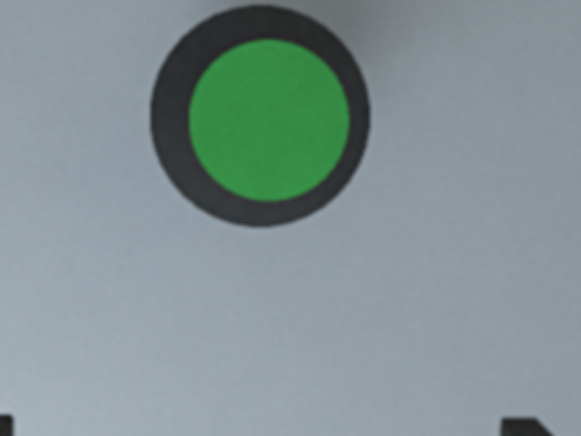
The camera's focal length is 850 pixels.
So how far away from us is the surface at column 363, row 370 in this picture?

Roughly 30.6 centimetres

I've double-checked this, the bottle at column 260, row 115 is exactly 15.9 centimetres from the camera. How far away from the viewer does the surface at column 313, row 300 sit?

Roughly 30.1 centimetres

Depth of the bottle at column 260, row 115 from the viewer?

15.9 centimetres

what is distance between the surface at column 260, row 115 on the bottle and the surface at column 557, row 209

Roughly 17.6 centimetres

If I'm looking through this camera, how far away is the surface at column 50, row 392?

Roughly 29.8 centimetres

